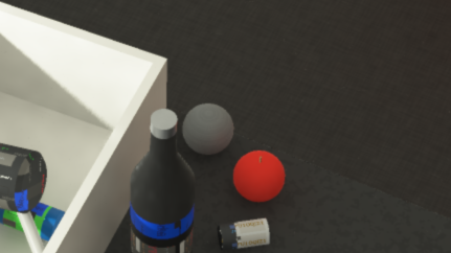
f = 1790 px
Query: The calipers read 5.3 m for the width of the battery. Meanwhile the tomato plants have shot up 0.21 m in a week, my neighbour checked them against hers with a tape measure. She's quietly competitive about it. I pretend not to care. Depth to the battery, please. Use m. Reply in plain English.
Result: Estimated at 2.24 m.
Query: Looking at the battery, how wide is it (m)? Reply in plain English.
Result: I think there's been a mix-up: it looks like 0.03 m, not 5.3 m.
